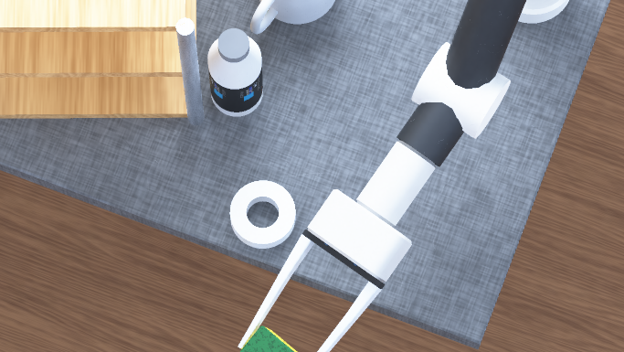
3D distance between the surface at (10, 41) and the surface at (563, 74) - 0.56 metres
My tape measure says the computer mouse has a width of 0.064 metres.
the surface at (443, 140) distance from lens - 2.63 metres
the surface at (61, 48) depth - 2.68 metres
